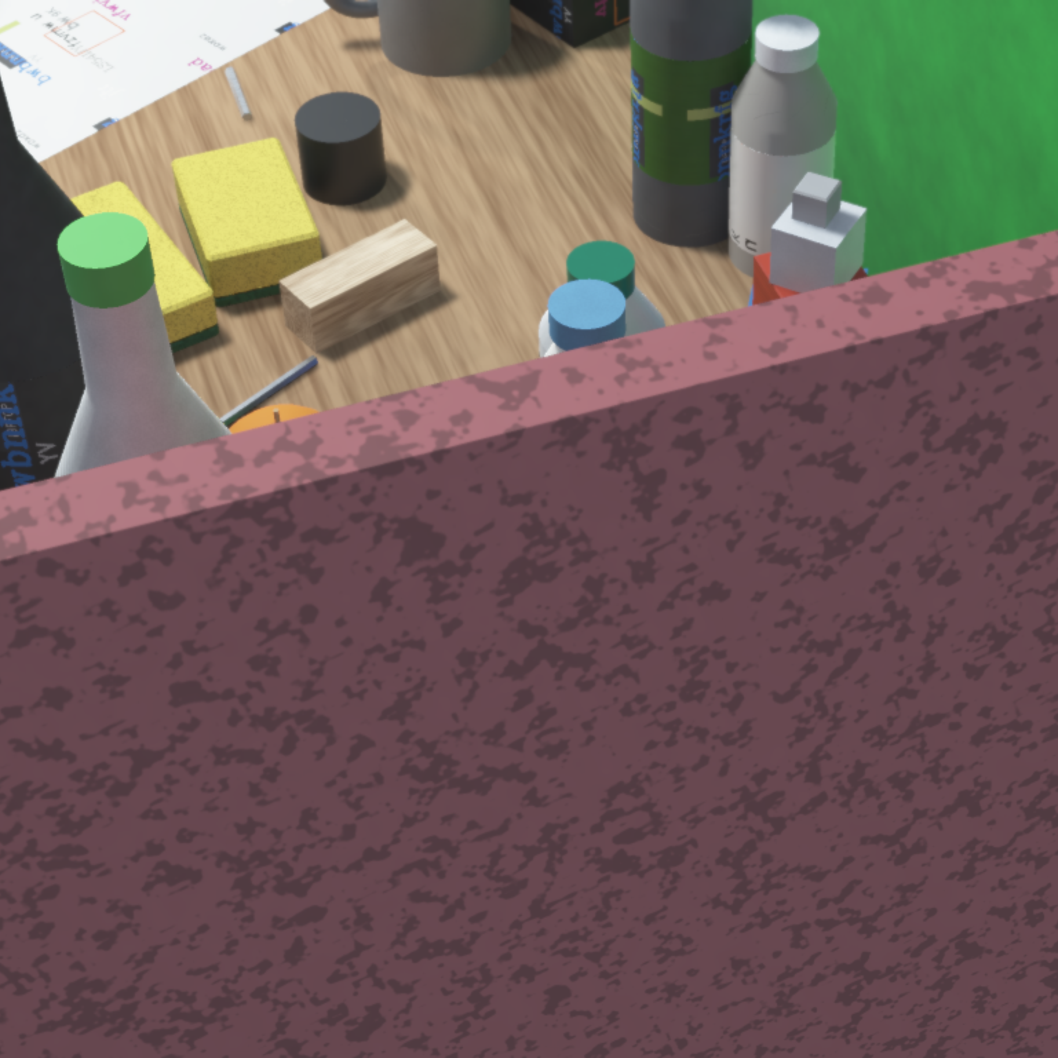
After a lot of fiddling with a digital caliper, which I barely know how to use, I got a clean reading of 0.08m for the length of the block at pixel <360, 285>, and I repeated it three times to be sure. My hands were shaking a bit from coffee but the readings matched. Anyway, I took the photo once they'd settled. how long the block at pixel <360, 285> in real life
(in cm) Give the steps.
Real size ≈ 8.0 cm, as given
There's nothing to calculate: the length is 8.0 cm.
